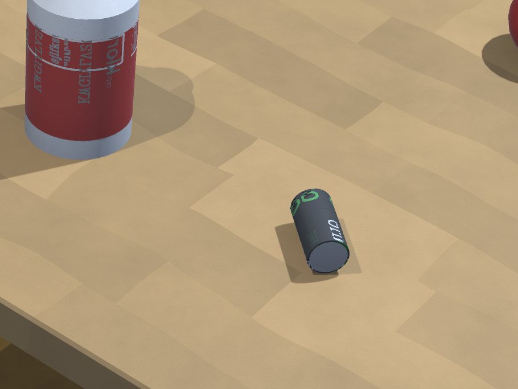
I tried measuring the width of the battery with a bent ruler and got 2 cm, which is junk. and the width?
2.5 cm
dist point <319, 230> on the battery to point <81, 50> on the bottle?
18.1 cm
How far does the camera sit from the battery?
101.6 cm
